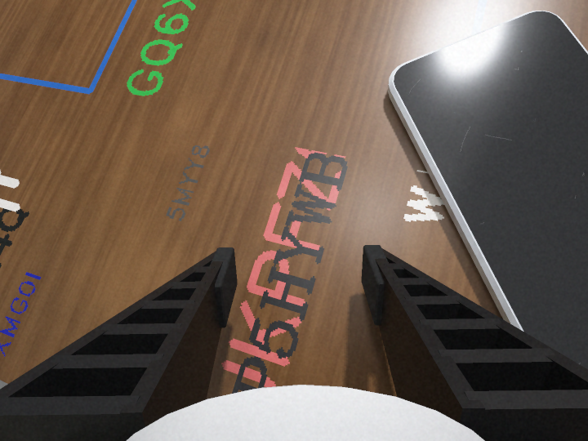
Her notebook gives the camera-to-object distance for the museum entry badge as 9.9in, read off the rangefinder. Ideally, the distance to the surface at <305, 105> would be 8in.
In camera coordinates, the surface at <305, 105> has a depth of 7in.
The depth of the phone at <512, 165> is 5in.
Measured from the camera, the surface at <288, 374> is 5in away.
